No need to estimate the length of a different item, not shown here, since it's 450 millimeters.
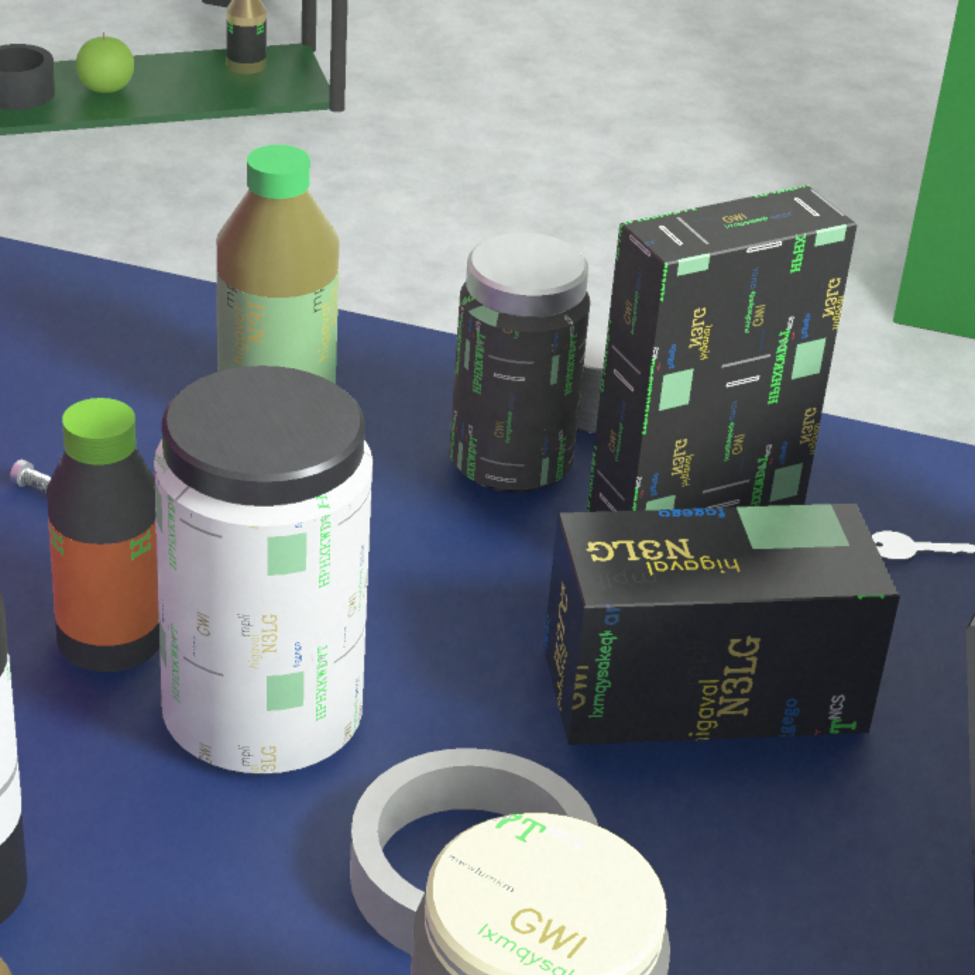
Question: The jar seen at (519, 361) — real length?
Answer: 125 millimeters

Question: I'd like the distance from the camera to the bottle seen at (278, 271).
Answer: 1036 millimeters

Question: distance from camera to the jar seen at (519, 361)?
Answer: 1014 millimeters

